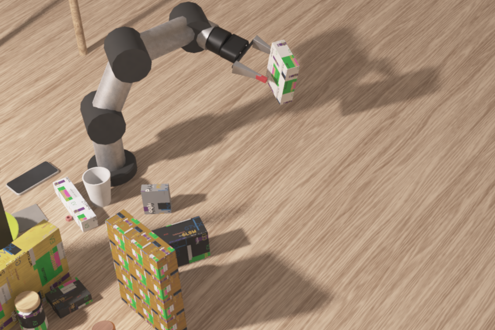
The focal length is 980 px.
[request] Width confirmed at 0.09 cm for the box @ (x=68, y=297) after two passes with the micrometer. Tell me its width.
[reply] That 0.09 cm doesn't fit this picture. I'd estimate 0.09 metres.
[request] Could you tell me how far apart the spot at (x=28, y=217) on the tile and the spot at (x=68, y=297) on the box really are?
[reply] Looks like 0.36 metres.
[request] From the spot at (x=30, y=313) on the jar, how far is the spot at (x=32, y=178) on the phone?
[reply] My estimate is 0.59 metres.
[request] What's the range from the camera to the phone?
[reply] About 2.78 metres.
